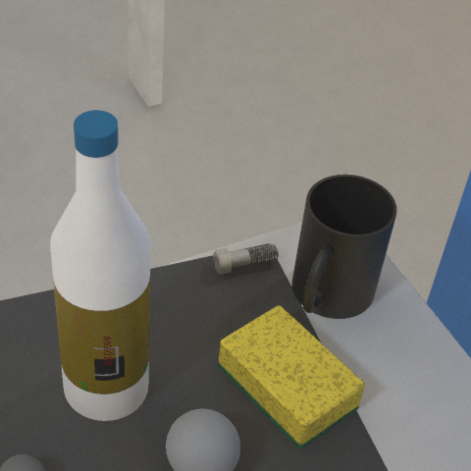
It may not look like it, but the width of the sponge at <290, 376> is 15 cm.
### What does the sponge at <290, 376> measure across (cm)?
15 cm

